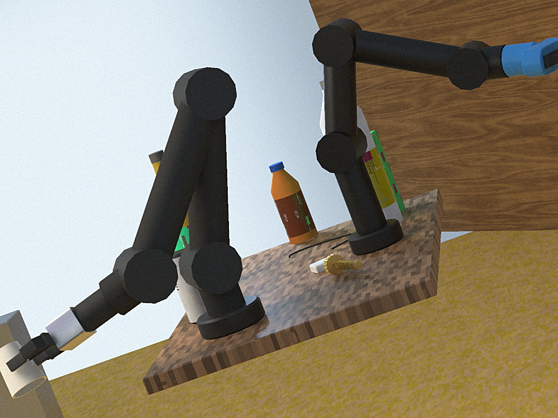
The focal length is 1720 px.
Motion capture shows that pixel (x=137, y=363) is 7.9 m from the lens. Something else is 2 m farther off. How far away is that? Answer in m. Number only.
9.9

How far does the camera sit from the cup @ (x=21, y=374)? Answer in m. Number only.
2.87

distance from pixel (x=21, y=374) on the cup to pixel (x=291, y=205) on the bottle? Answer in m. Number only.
0.88

